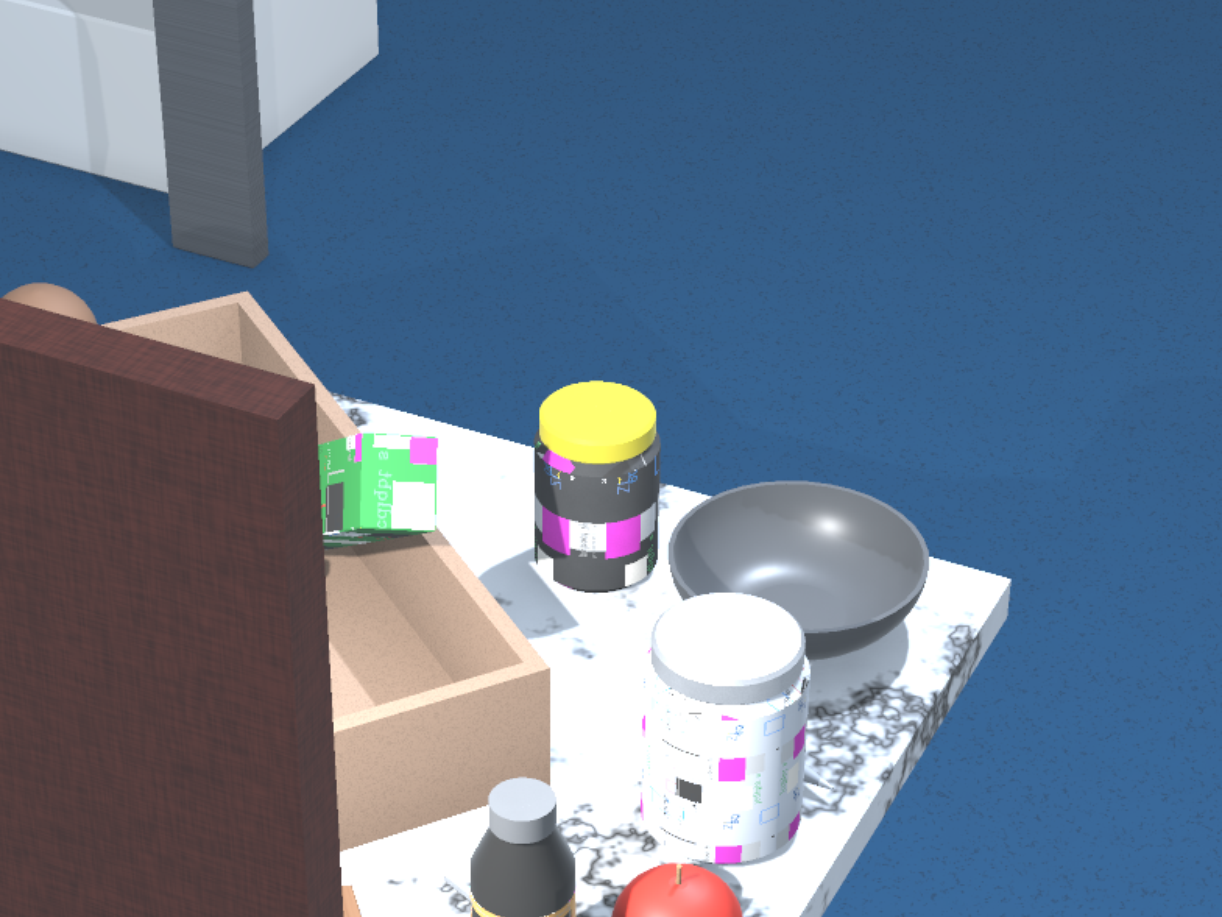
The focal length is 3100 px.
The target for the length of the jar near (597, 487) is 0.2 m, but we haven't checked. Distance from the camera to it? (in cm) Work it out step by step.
Real span: about 11.4 cm
Edge pixels: (597, 382), (597, 591)
Span in pixels = 591 - 382 = 209 px
Depth = focal length * real span / span in pixels = 3100 * 11.4 / 209 = 169.1 cm
